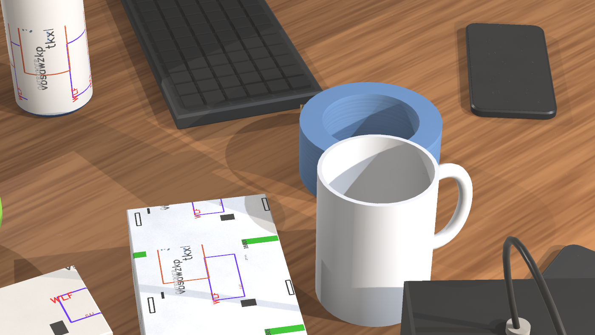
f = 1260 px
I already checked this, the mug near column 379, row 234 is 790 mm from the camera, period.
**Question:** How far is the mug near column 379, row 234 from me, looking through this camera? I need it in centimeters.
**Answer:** 79 centimeters

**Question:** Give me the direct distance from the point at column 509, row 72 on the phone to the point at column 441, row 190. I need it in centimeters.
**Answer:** 17.4 centimeters

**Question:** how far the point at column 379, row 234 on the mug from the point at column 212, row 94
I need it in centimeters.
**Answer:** 29.2 centimeters

